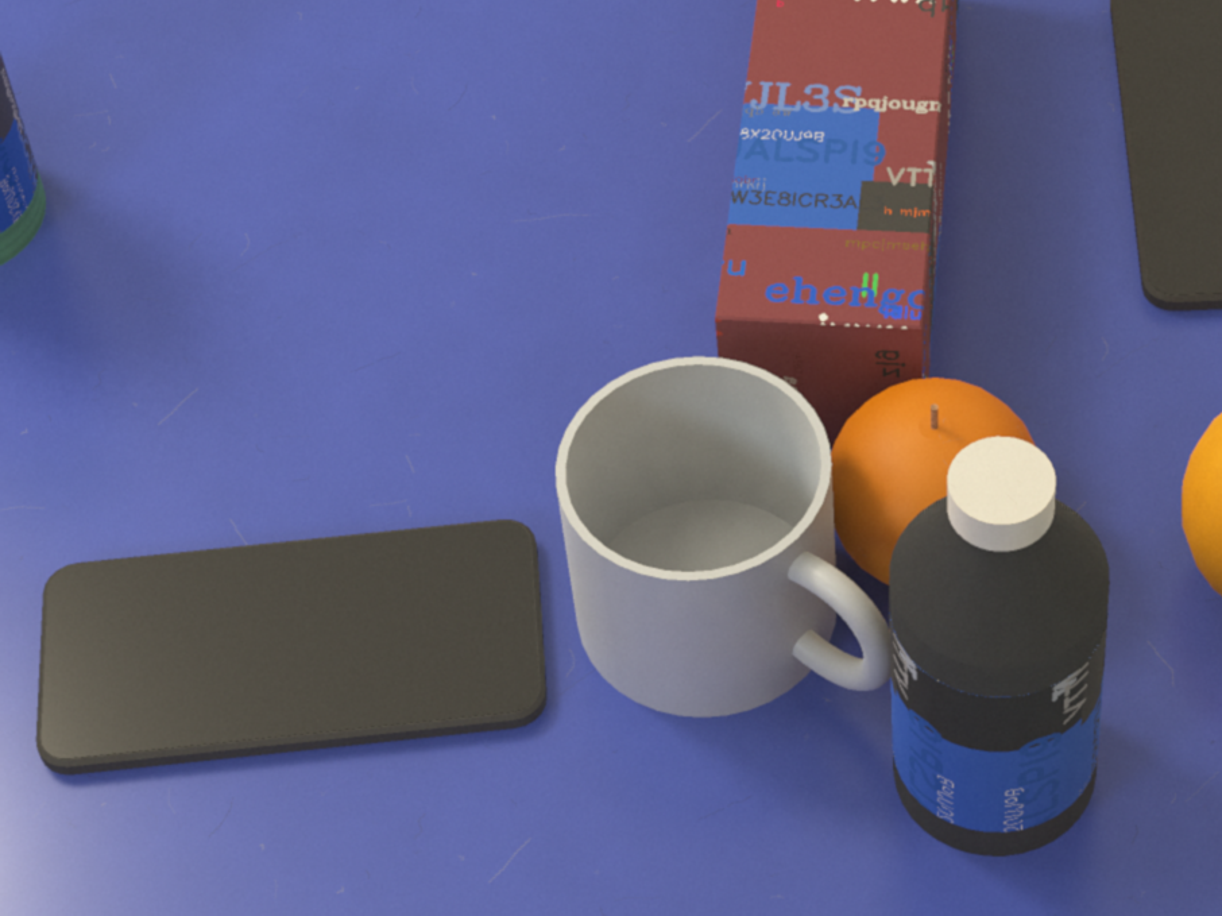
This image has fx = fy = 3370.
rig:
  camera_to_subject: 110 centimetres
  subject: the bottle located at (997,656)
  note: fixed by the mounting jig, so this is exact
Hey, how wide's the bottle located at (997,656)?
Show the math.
Distance = 110.0 cm (from the question)
Edge pixels: (890, 646), (1105, 646)
Apparent span = 1105 − 890 = 215 px
True span = distance × apparent span / focal length = 110.0 × 215 / 3370 = 7.0 cm
